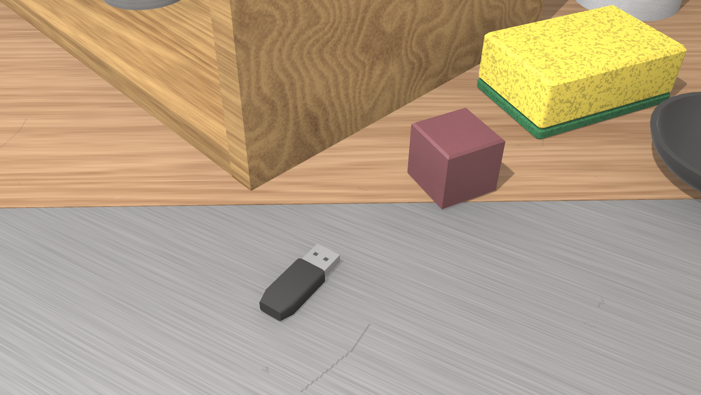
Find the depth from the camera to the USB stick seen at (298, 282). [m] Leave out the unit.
0.267
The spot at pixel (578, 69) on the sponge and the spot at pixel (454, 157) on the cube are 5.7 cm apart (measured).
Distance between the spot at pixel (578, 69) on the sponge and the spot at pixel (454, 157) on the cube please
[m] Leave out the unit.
0.057
